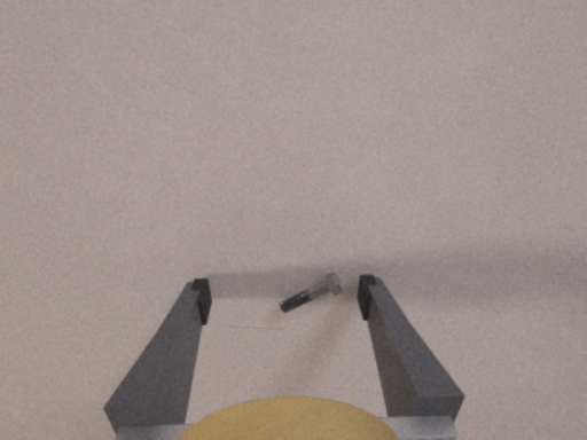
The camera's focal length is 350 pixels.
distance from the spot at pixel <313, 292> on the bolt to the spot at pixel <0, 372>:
168mm
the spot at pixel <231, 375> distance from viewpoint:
192mm
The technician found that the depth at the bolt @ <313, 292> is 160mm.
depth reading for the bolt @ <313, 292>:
160mm
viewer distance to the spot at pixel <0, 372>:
185mm
